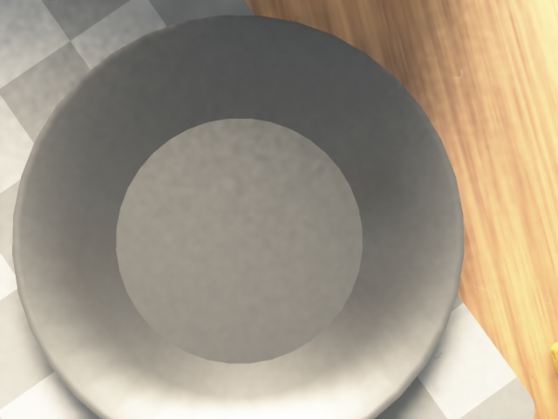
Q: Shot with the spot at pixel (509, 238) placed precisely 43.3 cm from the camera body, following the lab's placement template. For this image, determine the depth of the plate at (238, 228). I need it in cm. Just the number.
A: 42.7
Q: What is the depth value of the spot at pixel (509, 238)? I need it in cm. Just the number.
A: 43.3
